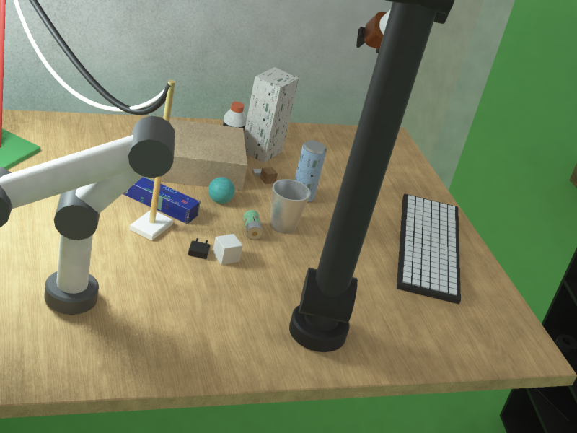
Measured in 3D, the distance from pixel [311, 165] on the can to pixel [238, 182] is 0.17 m.
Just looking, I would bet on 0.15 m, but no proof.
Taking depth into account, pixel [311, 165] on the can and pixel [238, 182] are 0.17 m apart.
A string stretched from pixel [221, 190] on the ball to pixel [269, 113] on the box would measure 0.25 m.
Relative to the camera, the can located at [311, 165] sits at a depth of 2 m.
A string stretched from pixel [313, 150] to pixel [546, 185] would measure 2.67 m.
